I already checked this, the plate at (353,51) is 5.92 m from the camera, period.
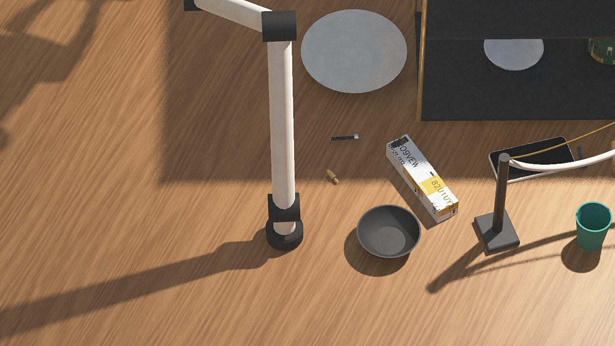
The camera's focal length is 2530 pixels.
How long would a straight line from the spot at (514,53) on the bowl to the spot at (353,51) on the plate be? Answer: Around 0.37 m
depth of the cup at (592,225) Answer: Around 5.61 m
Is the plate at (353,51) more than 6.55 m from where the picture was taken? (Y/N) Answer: N
